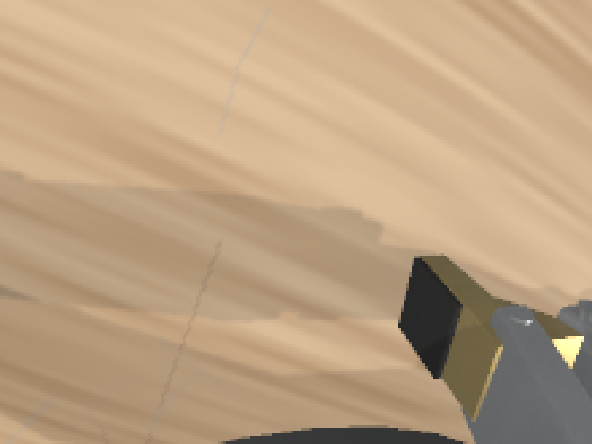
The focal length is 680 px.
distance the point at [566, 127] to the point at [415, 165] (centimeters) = 3.3
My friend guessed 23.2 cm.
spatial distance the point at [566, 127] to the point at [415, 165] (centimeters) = 3.3
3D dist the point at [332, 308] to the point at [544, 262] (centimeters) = 4.7
